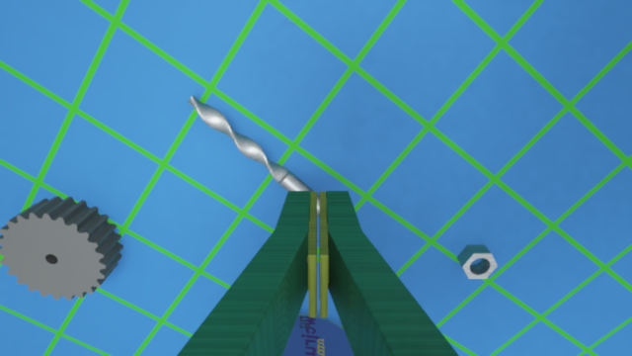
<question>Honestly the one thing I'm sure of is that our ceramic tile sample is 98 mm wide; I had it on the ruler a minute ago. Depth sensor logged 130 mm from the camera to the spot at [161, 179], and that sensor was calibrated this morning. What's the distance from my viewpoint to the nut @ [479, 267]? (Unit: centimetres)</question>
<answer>14.4</answer>
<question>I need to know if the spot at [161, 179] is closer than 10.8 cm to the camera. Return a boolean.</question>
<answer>False</answer>
